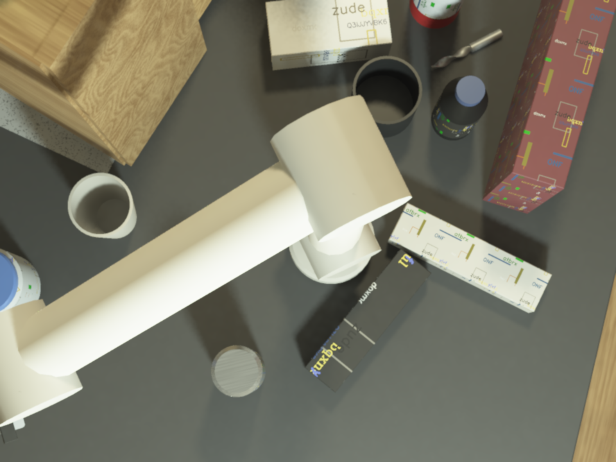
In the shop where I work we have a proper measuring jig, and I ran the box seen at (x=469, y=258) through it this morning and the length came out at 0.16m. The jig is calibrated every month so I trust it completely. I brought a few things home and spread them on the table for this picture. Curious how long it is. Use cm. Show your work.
Physical size ≈ 16.0 cm (your figure)
Answer: 16.0 cm
